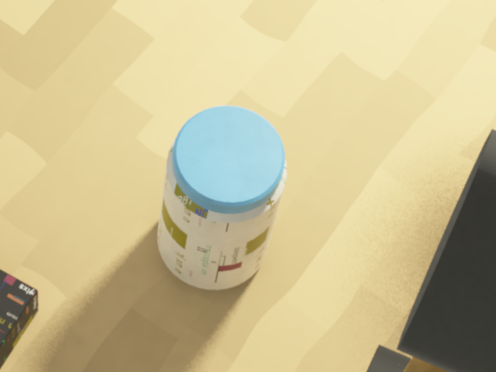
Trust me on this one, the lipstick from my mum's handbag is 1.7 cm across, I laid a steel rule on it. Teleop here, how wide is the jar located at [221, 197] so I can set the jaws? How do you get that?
Distance ≈ 111.5 cm
Opposite edges: (163, 186), (277, 209)
Size in the image = √((277 - 163)² + (209 - 186)²) = 116 px
Focal length ≈ 1750 px
Real size = distance · size in the image / focal length = 111.5 · 116 / 1750 = 7.4 cm
